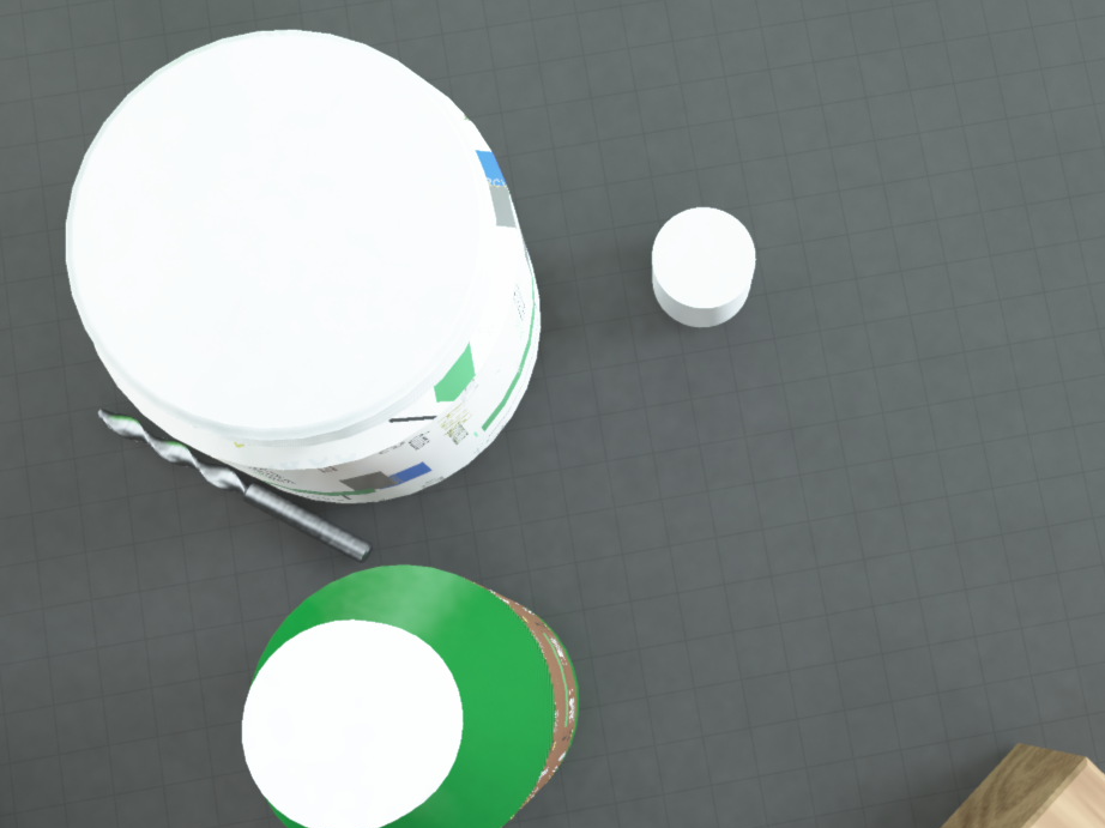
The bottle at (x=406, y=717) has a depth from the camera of 25 cm.
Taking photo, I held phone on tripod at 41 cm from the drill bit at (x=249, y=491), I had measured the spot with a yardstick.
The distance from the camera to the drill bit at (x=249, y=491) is 41 cm.
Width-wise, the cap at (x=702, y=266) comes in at 2 cm.
